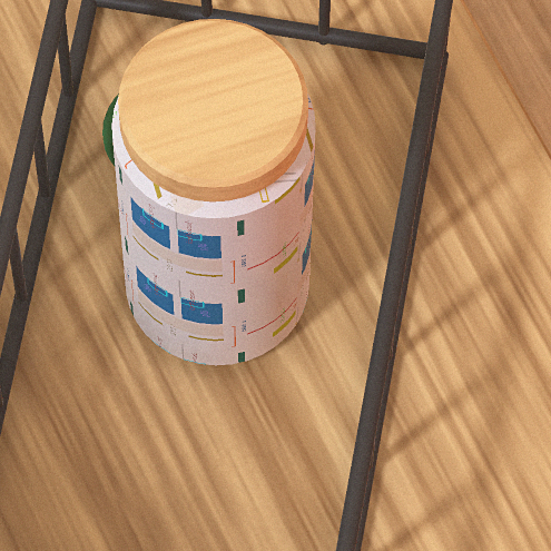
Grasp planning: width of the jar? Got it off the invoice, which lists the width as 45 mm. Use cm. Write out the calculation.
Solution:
Physical span = 4.5 cm (as stated)
Answer: 4.5 cm
